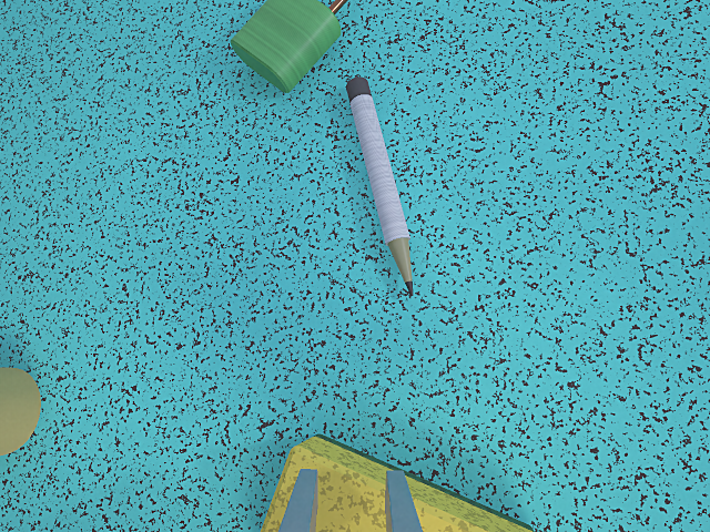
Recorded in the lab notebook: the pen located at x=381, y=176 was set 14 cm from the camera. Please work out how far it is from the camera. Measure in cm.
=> 14 cm
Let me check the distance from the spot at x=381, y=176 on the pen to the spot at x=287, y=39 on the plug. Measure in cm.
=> 5.8 cm
